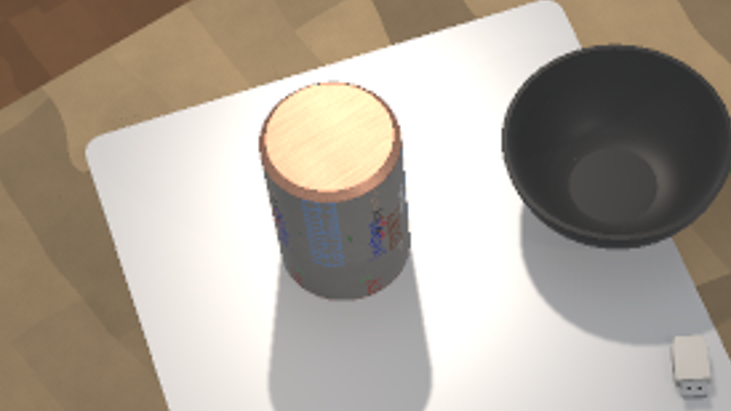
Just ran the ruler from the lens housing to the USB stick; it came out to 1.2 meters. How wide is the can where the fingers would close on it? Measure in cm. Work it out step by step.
Distance from the camera ~ 95.4 cm
Edges: (271, 197), (404, 185)
Apparent span = sqrt((404 - 271)**2 + (197 - 185)**2) = 134 px
Focal length ~ 1850 px
Physical span = distance from the camera * apparent span / focal length = 95.4 * 134 / 1850 = 6.9 cm
